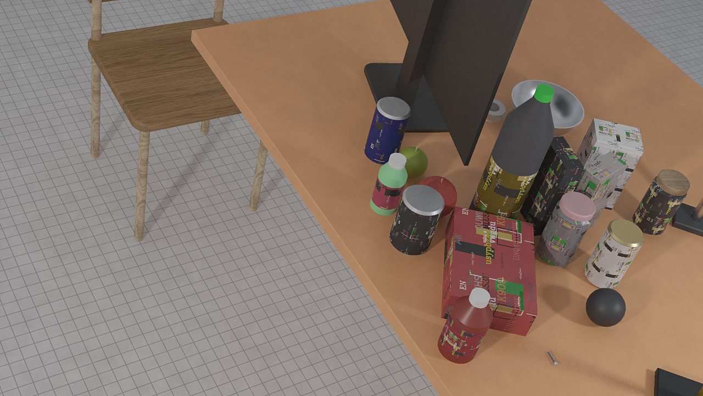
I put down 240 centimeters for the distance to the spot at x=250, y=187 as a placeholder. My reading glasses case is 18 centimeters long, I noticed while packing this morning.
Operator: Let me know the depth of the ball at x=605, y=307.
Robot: Estimated at 156 centimeters.
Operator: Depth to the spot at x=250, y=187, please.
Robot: Maybe 302 centimeters.
